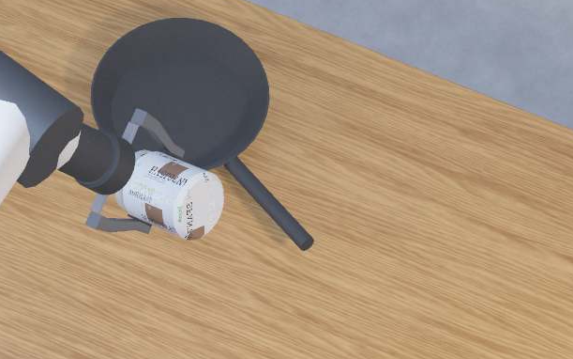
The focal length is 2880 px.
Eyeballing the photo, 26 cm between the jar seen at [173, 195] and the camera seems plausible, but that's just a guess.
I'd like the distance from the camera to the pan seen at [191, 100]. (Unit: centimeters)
390 cm from the camera.
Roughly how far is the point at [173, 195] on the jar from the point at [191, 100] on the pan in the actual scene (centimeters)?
Looks like 52 cm.
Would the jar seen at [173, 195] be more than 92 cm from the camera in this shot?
yes
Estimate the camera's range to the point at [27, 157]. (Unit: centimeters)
Depth: 315 cm.
